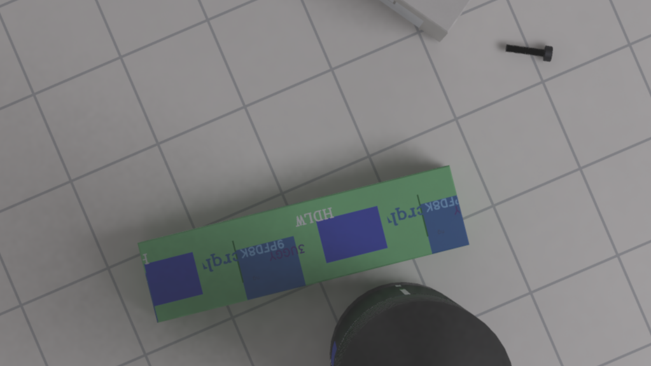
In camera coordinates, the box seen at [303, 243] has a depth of 4.1 ft.
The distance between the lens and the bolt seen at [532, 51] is 4.2 ft.
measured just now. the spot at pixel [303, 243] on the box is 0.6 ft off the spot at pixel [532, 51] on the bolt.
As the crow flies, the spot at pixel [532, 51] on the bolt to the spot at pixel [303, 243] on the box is 0.6 ft.
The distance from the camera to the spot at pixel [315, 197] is 4.2 ft.
